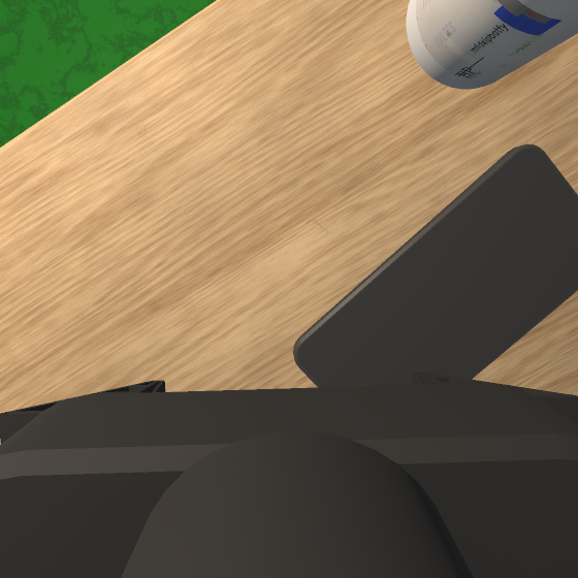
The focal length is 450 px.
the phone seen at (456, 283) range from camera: 22 centimetres
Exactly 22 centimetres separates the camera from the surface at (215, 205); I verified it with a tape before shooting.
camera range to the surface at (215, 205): 22 centimetres
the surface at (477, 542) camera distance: 8 centimetres
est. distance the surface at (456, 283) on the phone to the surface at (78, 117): 20 centimetres
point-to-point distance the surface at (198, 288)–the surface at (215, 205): 4 centimetres
